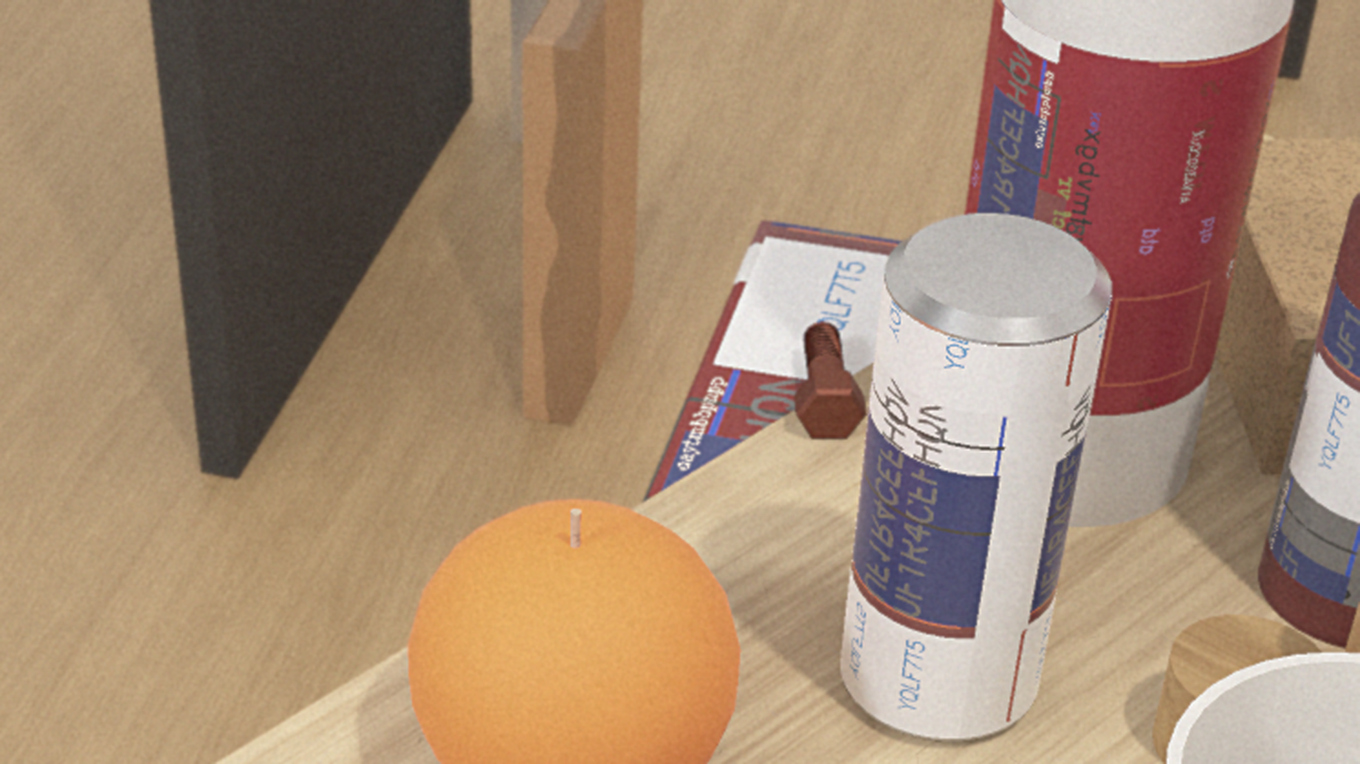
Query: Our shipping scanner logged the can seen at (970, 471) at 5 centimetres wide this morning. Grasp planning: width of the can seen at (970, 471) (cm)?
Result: 5 centimetres
